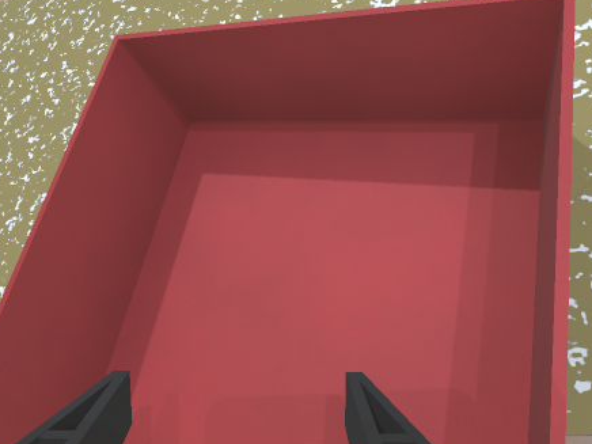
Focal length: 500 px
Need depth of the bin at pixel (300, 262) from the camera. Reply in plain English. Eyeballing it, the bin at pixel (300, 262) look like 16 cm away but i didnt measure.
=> It's about 16.6 cm away.
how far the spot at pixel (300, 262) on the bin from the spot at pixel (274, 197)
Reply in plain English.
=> roughly 2.7 cm
